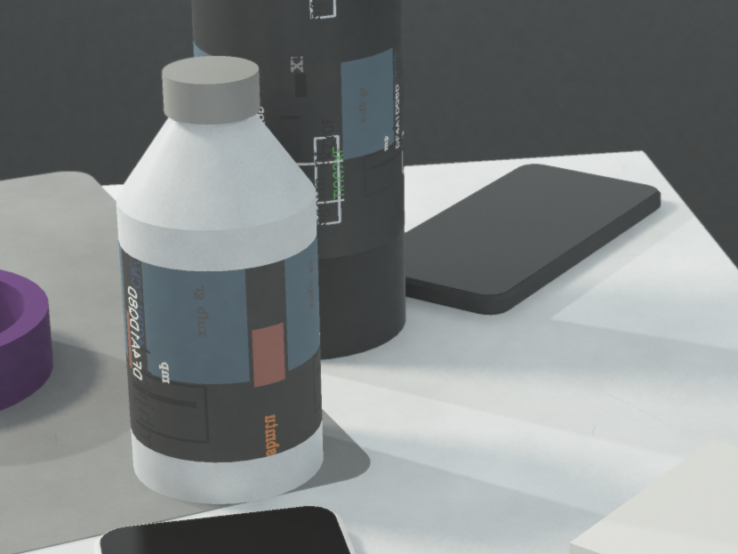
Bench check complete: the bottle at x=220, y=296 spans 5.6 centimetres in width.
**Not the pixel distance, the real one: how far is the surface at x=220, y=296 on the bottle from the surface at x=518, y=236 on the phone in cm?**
~22.3 centimetres

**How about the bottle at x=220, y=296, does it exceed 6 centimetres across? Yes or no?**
No

